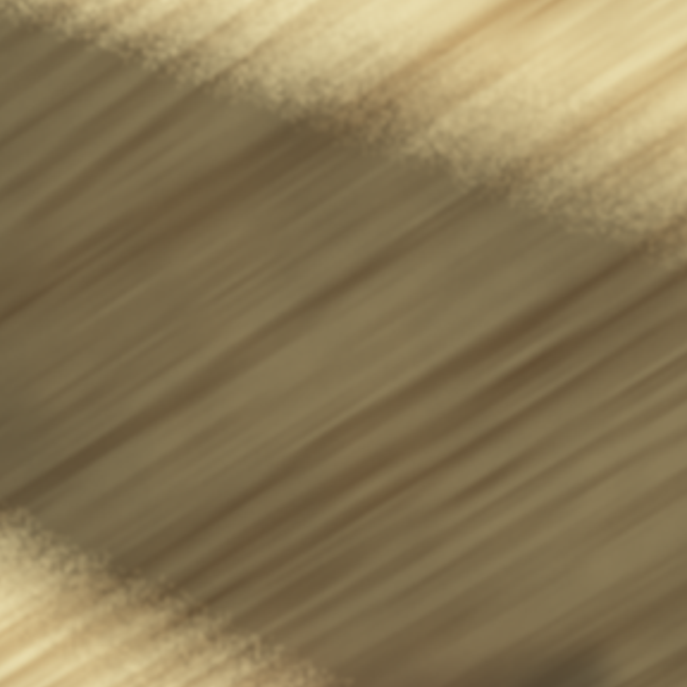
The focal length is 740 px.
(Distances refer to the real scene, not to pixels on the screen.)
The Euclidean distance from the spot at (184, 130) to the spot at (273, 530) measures 92 millimetres.
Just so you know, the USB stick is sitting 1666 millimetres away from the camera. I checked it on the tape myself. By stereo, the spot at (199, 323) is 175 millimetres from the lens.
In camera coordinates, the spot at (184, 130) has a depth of 176 millimetres.
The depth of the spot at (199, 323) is 175 millimetres.
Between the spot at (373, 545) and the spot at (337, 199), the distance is 79 millimetres.
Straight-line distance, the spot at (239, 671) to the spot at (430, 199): 117 millimetres.
